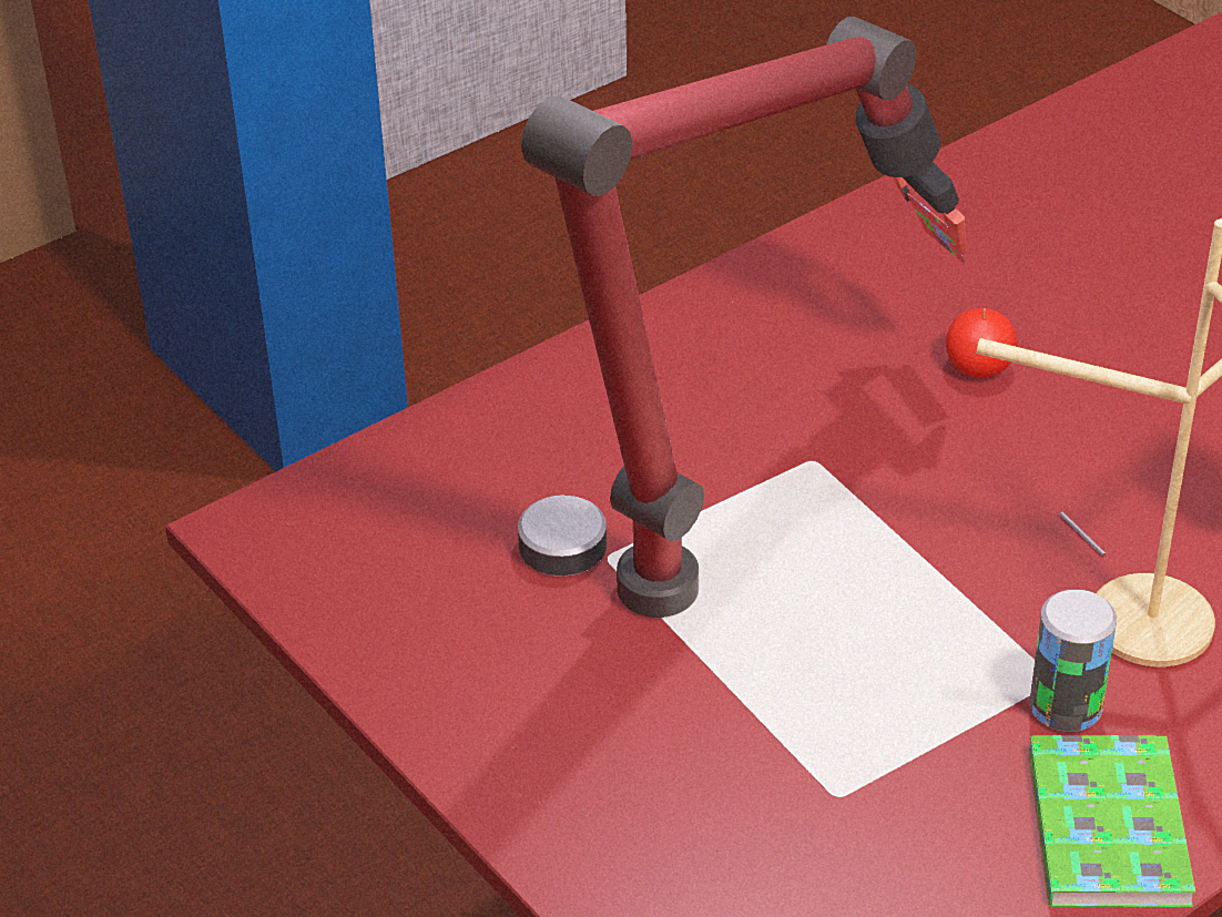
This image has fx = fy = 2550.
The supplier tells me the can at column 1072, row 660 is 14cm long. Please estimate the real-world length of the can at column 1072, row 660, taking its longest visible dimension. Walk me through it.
True span = 14.0 cm, as given
There's nothing to calculate: the length is 14.0 cm.
